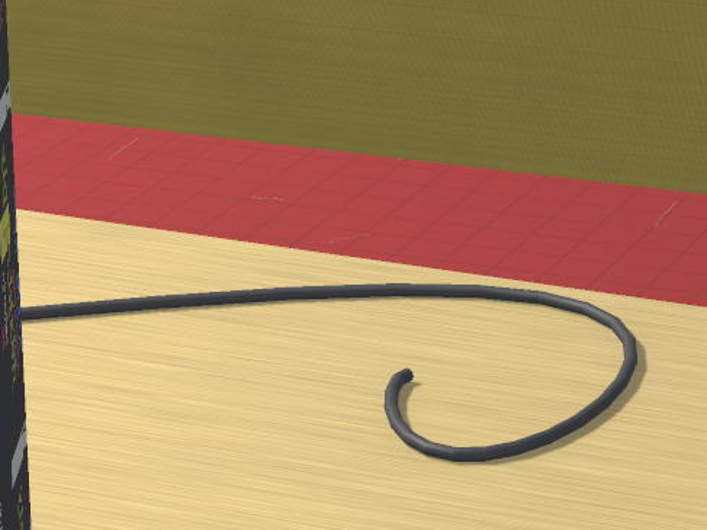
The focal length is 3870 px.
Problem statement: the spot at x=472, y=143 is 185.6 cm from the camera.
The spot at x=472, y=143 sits 185.6 cm from the camera.
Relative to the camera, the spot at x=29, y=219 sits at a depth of 148.1 cm.
